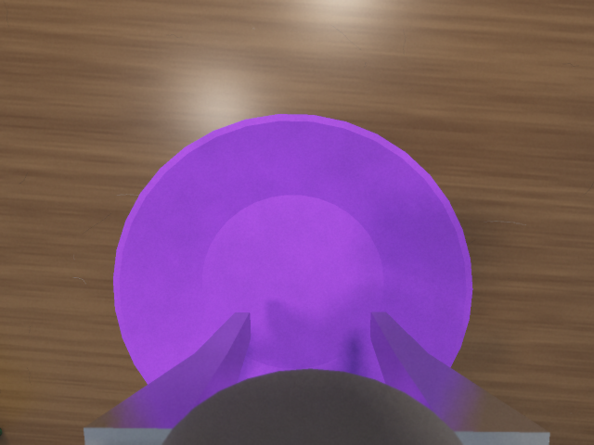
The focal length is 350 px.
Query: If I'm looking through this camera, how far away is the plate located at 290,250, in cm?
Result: 18.6
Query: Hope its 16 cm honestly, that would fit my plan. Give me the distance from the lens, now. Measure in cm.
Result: 18.6
